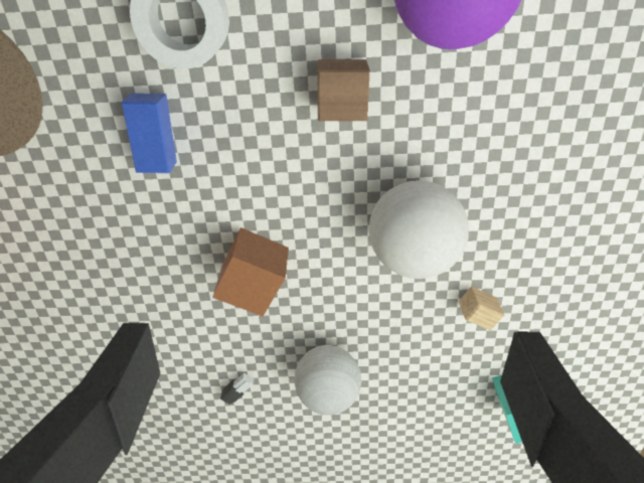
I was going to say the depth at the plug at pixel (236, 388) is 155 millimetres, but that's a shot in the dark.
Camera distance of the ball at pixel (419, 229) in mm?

About 298 millimeters from the camera.

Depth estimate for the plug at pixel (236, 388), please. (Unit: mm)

Maybe 444 millimeters.

